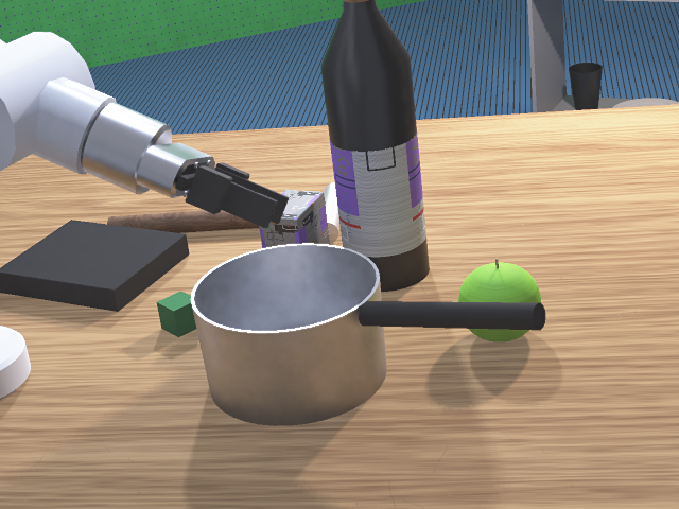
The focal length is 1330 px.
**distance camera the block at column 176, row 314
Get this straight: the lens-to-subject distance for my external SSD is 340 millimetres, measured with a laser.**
Approximately 1315 millimetres.

